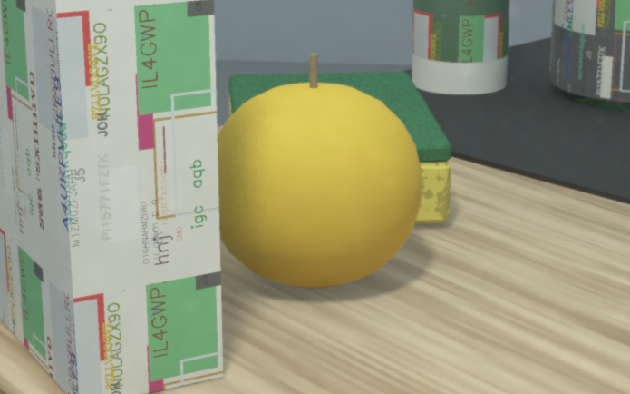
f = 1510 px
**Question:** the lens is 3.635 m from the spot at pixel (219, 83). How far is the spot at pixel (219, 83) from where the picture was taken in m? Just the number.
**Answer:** 3.635

